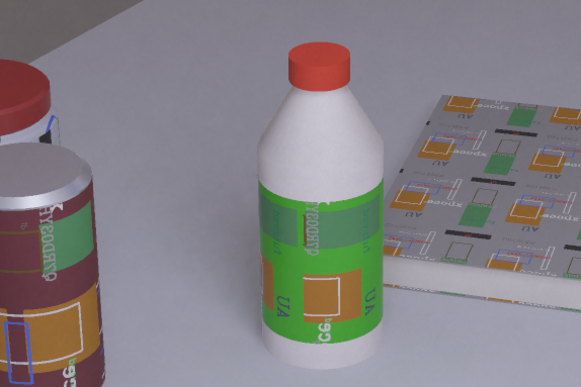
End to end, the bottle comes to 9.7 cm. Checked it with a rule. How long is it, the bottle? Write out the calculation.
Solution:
Physical size ≈ 9.7 cm (given)
Answer: 9.7 cm
